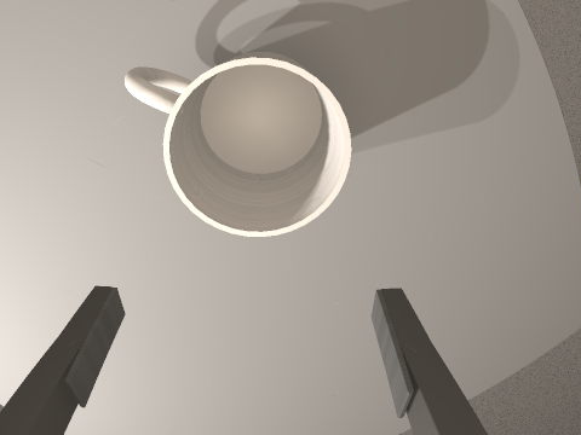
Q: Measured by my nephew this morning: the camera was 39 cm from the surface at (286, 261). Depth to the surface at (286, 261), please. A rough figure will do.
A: 39 cm
